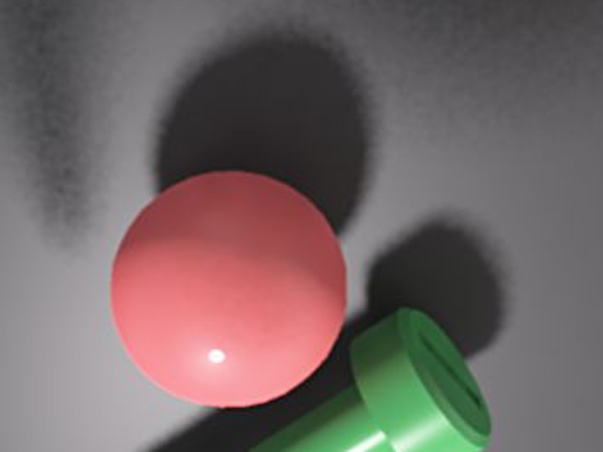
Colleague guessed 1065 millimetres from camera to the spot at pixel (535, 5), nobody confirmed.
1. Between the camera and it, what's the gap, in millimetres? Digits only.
136
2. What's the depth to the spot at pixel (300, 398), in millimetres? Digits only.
175
